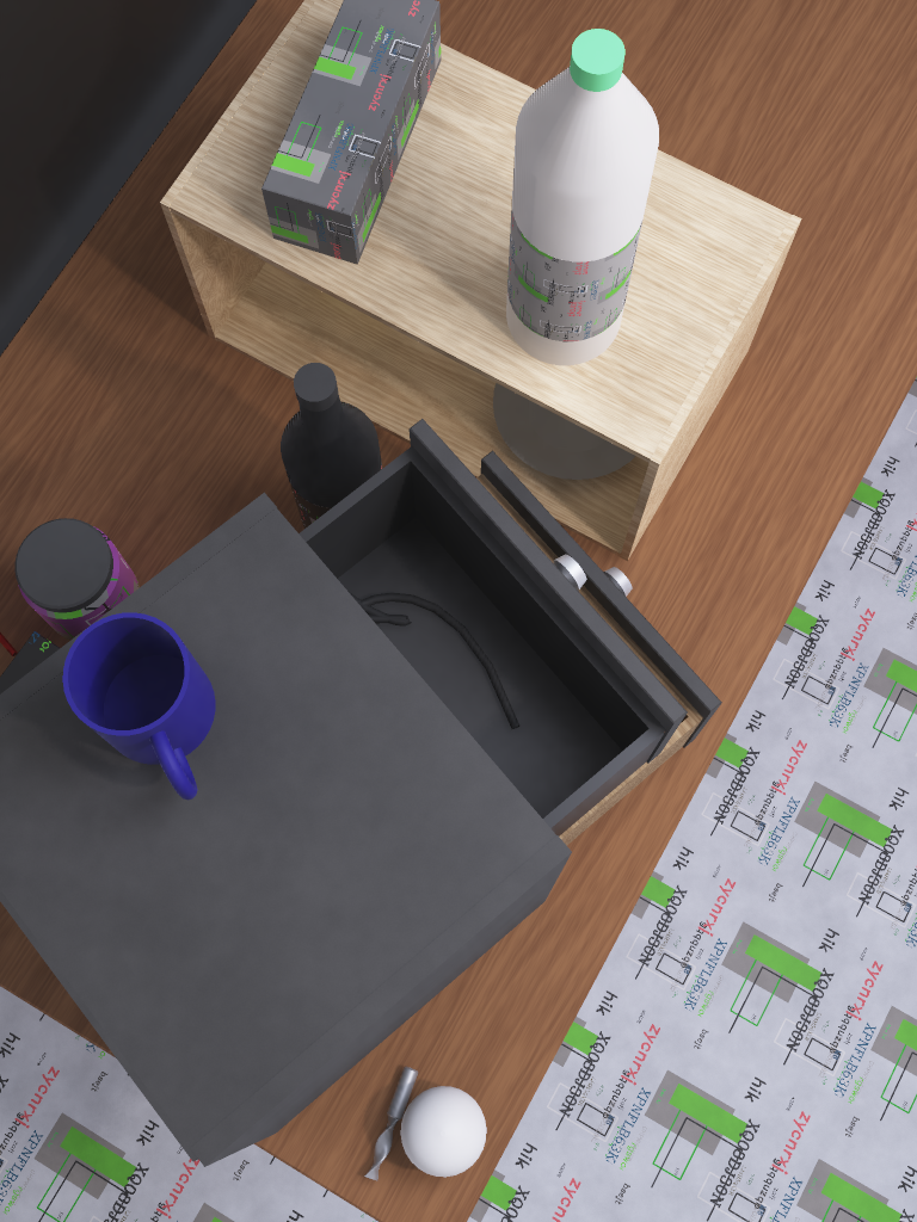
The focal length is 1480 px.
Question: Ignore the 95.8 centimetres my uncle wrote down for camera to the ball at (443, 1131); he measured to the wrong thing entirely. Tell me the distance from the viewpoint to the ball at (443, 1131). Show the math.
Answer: Physical size ≈ 6.4 cm
Edge pixels: (401, 1131), (485, 1131)
Apparent size = 485 − 401 = 84 px
Depth = focal length × physical size / apparent size = 1480 × 6.4 / 84 = 112.8 cm
